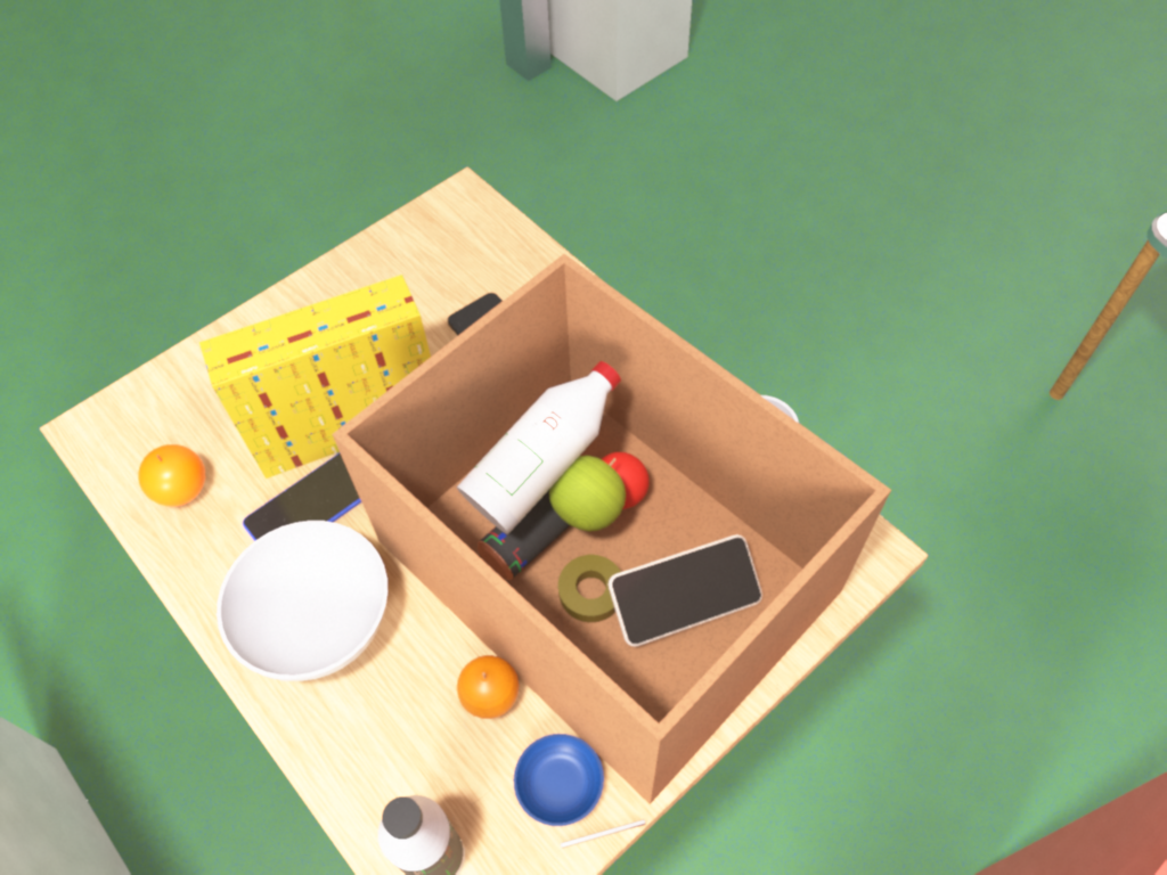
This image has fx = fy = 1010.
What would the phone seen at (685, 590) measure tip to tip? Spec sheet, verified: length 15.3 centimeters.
15.3 centimeters.
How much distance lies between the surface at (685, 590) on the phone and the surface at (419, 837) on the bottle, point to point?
36.6 centimeters.
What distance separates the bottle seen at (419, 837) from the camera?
79.7 centimeters.
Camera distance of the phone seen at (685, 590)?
103.1 centimeters.
